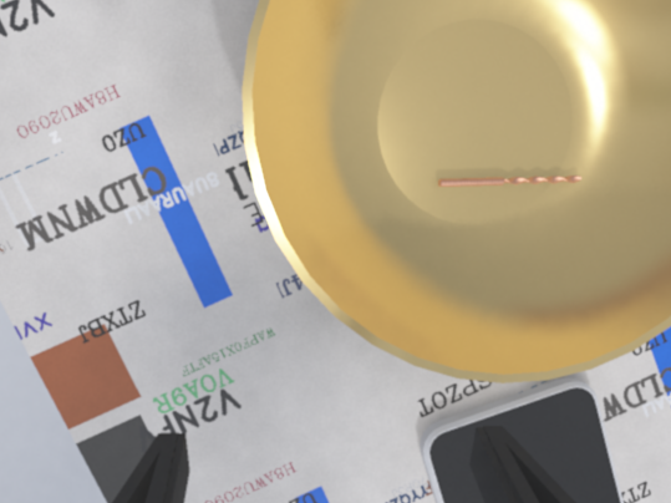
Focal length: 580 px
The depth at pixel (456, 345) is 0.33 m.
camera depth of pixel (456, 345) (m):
0.33
